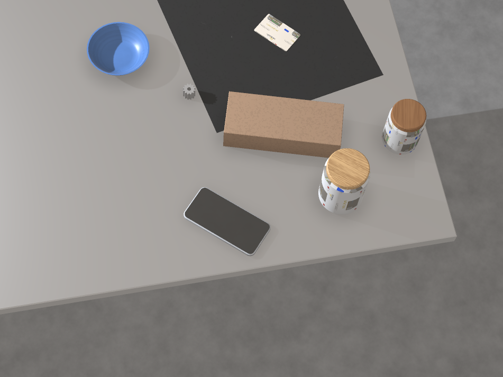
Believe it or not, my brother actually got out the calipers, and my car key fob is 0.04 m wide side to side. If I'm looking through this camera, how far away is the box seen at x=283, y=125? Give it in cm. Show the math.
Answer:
Real span ≈ 10.9 cm
Edges: (280, 152), (286, 97)
Span in the image = √((286 − 280)² + (152 − 97)²) = 55 px
Focal length ≈ 1050 px
Depth = focal length × real span ÷ span in the image = 1050 × 10.9 ÷ 55 = 208.1 cm
